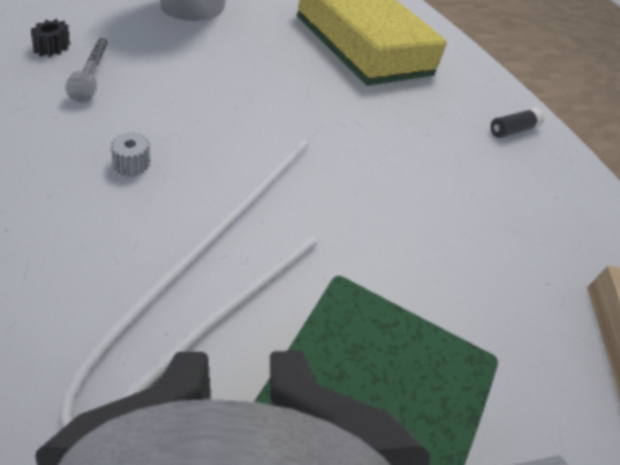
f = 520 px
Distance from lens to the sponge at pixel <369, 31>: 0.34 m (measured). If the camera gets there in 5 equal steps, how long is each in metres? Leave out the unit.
0.068
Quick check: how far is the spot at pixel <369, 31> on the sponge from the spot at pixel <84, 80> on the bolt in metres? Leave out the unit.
0.191
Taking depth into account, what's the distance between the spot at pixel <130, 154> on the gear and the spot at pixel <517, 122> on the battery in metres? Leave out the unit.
0.255
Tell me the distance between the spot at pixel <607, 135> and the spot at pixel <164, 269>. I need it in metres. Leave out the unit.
2.493
